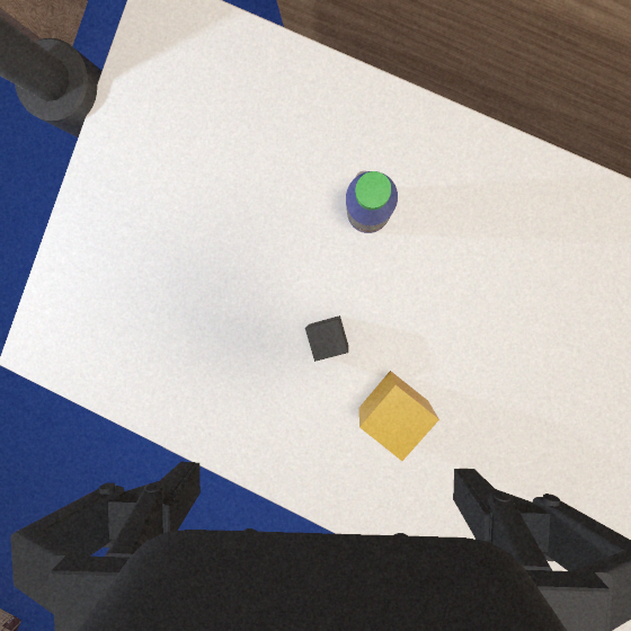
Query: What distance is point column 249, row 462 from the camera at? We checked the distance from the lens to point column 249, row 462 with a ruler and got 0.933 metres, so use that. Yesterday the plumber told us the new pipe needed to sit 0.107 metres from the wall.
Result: 0.933 metres.
